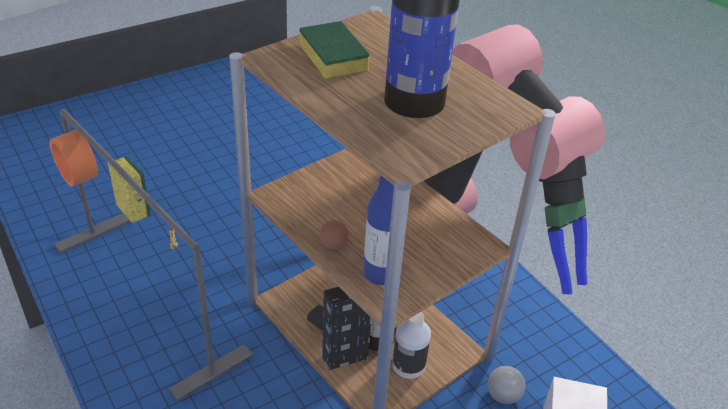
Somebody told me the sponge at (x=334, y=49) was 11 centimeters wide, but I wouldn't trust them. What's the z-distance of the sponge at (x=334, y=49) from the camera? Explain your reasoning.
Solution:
Physical size ≈ 8.3 cm
Endpoints: (307, 54), (361, 44)
Size in pixels = √((361 - 307)² + (54 - 44)²) = 55 px
Focal length ≈ 780 px
Depth = focal length · physical size / size in pixels = 780 · 8.3 / 55 = 117.7 cm
